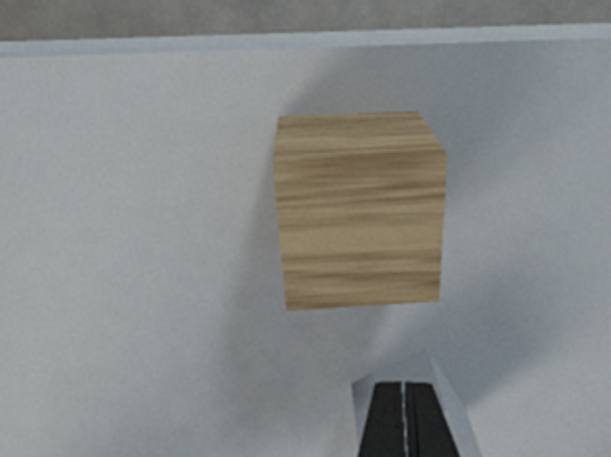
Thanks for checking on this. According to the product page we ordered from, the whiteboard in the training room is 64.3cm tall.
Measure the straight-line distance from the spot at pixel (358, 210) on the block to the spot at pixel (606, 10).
Approx. 85.5cm.
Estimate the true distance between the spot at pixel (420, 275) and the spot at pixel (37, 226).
Approx. 16.5cm.
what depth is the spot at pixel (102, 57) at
Approx. 23.5cm.
